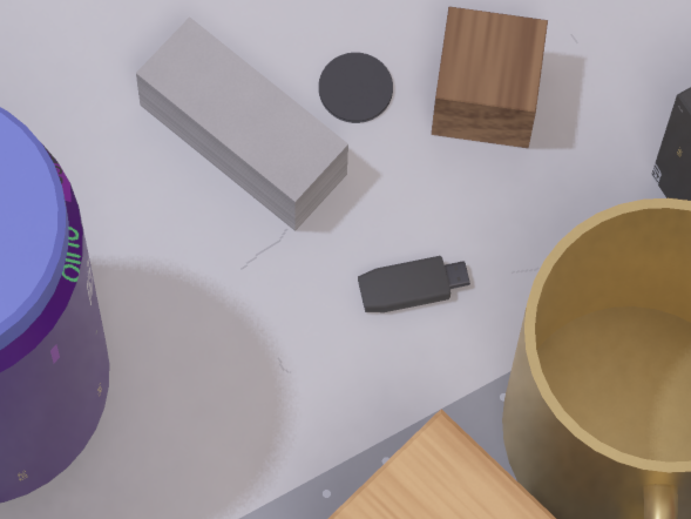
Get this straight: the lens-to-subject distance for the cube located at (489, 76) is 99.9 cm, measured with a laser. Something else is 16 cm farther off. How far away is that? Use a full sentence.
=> That comes to 115.9 cm.
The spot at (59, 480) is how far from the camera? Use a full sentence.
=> The camera is separated from the spot at (59, 480) by 98.5 cm.
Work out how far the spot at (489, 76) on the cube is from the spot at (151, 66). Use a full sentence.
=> Measured in 3D, the distance from the spot at (489, 76) on the cube to the spot at (151, 66) is 11.6 cm.
